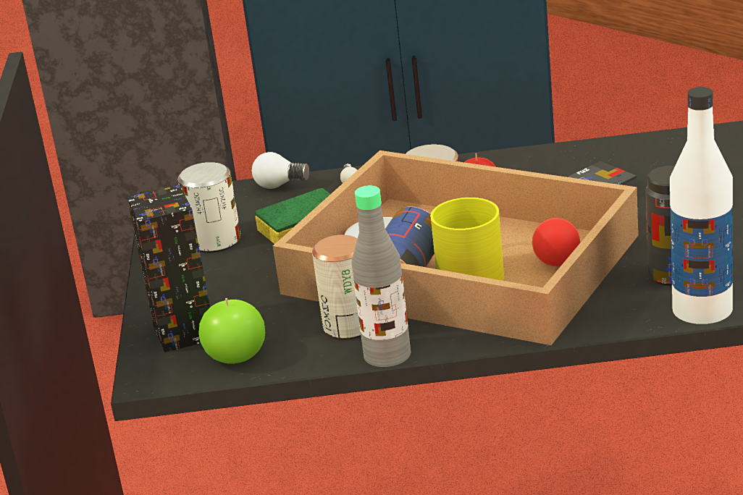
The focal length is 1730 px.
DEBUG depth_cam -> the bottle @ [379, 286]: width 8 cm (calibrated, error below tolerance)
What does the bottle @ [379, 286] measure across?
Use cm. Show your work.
Real size = 8.0 cm (from the question)
So the width is 8.0 cm.
